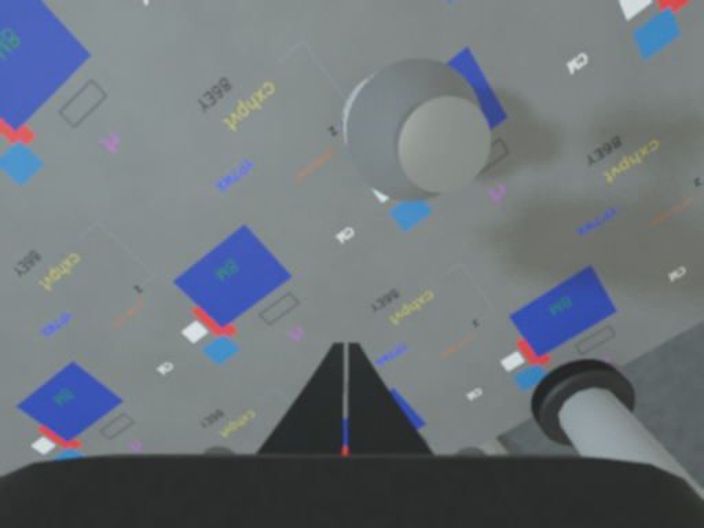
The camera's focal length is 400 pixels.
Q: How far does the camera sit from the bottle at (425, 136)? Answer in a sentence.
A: That's 12.7 cm.
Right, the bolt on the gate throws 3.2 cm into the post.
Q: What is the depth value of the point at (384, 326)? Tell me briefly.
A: About 34.9 cm from the camera.
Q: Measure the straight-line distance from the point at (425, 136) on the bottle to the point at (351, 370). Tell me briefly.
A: Roughly 7.8 cm.
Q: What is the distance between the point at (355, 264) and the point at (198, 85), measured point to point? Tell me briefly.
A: ~17.1 cm
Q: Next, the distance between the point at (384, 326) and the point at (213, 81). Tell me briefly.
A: Roughly 22.9 cm in a straight line.
